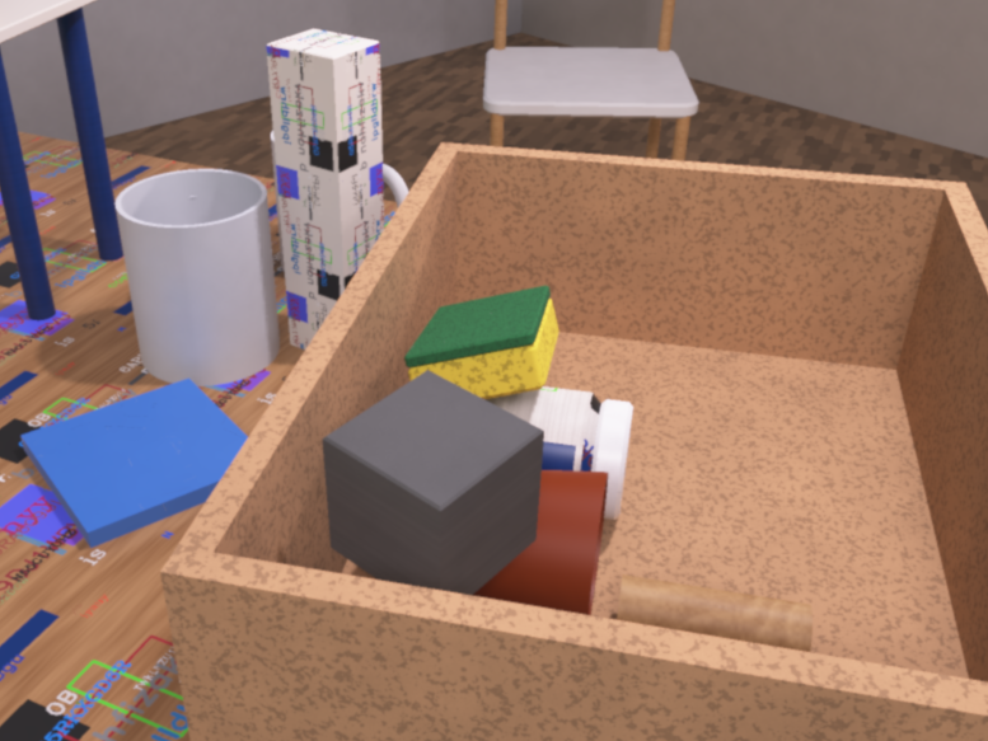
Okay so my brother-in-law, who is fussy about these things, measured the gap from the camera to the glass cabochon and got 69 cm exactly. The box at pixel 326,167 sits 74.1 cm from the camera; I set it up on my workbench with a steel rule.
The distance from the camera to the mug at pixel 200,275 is 75.3 cm.
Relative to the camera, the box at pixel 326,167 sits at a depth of 74.1 cm.
